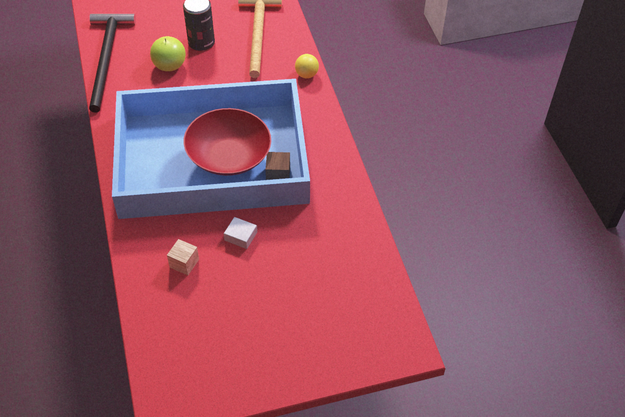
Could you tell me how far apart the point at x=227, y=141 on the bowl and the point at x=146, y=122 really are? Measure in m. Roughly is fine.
0.2m

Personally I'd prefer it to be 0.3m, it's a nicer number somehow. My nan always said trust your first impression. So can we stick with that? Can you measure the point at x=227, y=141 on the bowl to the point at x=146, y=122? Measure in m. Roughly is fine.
0.2m

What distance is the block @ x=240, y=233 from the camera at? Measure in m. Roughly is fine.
1.7m

